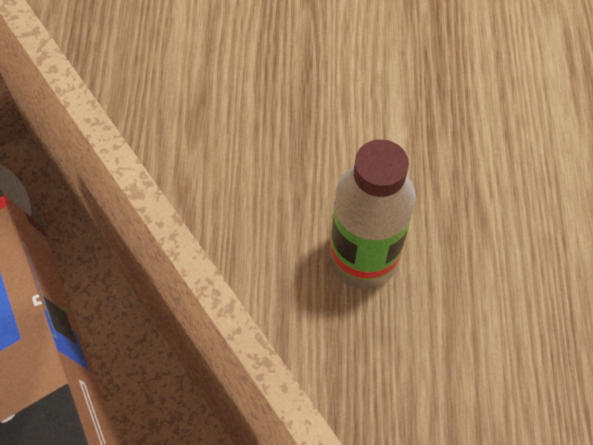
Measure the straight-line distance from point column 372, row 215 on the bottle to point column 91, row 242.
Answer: ~20.6 cm.
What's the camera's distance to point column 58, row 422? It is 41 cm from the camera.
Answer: 41 cm.
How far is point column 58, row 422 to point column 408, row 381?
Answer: ~25.8 cm.
